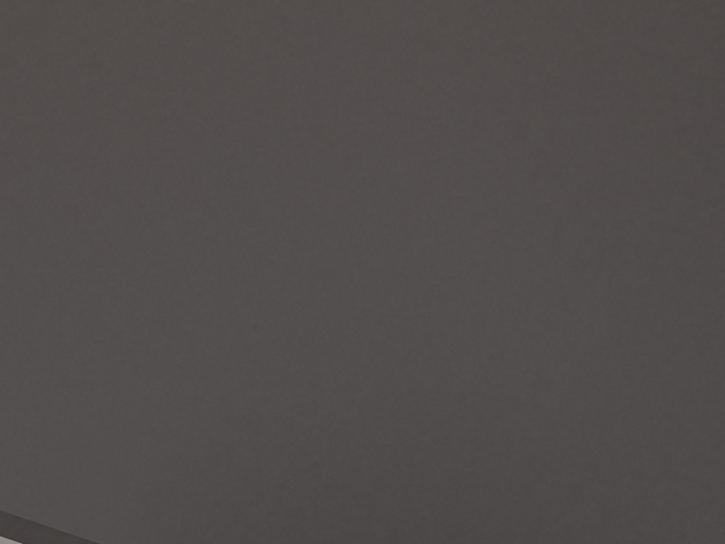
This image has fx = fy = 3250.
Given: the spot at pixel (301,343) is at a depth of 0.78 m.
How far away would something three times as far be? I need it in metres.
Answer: 2.34 m
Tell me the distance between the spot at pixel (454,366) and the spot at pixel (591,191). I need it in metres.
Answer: 0.074 m
